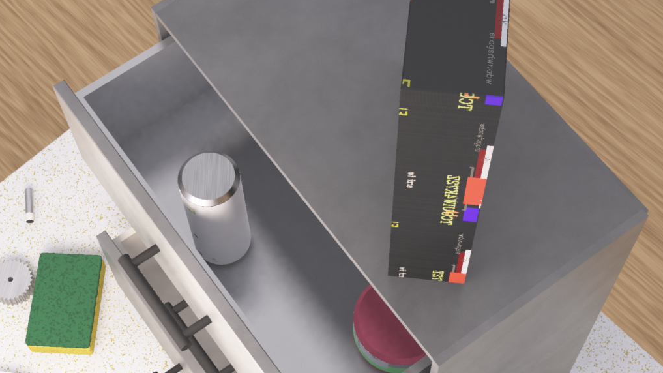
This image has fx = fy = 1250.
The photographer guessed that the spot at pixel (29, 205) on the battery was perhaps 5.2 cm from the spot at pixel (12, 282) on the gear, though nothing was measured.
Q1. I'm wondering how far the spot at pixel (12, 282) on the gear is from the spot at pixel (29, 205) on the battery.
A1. About 10.6 cm apart.

